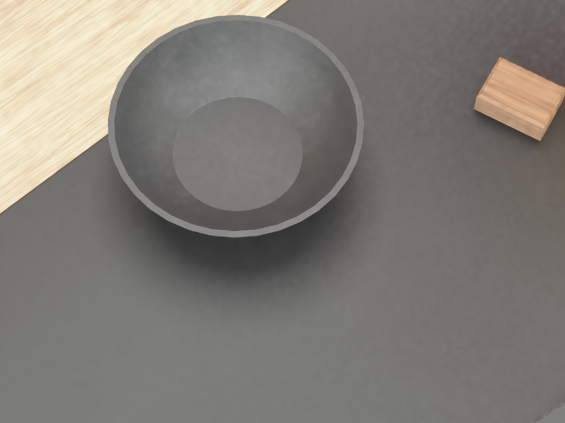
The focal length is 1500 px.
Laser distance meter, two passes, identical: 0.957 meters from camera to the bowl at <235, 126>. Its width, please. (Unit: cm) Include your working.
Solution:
Depth ≈ 95.7 cm (your figure)
Endpoints: (107, 126), (363, 126)
Size in pixels = 363 − 107 = 256 px
Actual size = depth × size in pixels ÷ focal length = 95.7 × 256 ÷ 1500 = 16.3 cm
